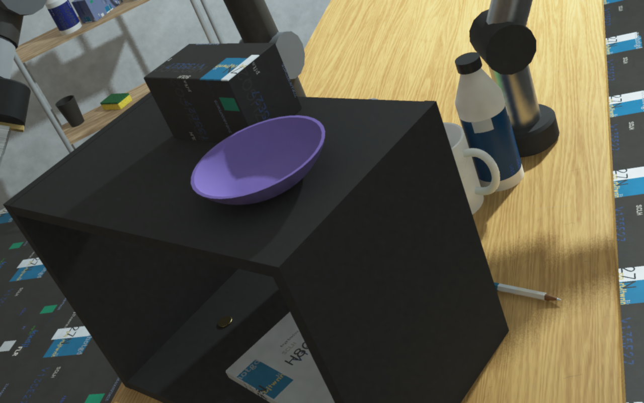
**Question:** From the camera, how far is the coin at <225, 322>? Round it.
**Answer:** 102 cm.

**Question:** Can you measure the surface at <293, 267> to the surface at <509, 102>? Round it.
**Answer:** 56 cm.

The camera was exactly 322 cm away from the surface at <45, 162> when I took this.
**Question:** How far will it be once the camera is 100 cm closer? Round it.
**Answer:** 222 cm.

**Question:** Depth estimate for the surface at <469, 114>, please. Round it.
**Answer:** 101 cm.

